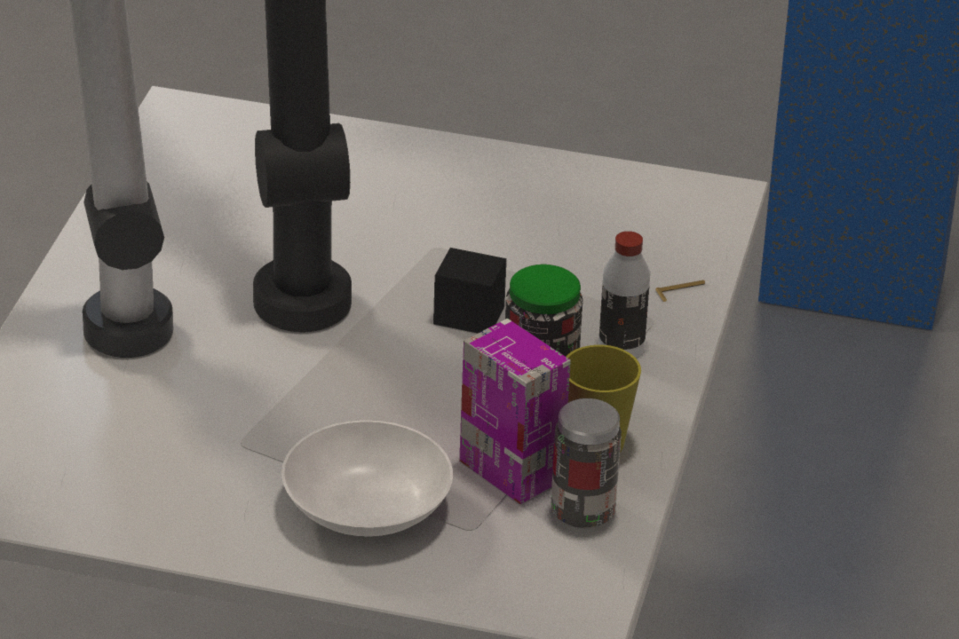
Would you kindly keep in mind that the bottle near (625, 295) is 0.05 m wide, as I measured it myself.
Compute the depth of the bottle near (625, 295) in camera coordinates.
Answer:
The camera is 3.44 m from the bottle near (625, 295).
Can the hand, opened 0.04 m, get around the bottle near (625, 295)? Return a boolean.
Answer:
false
